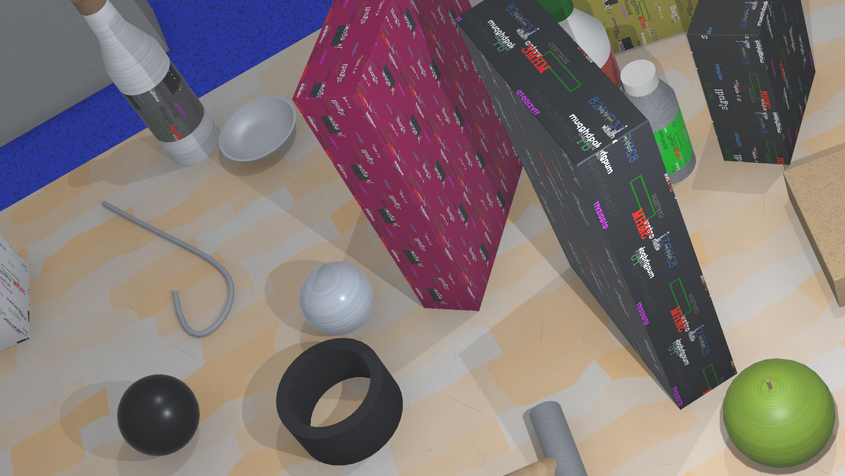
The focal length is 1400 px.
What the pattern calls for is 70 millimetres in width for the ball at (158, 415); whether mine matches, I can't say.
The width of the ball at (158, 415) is 71 millimetres.
